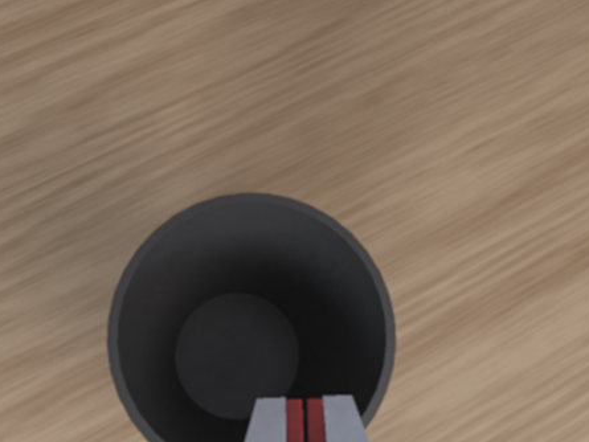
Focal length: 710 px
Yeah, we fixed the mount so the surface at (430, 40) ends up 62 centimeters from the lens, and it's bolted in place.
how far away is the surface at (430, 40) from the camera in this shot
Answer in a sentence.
The surface at (430, 40) is at a depth of 62 centimeters.

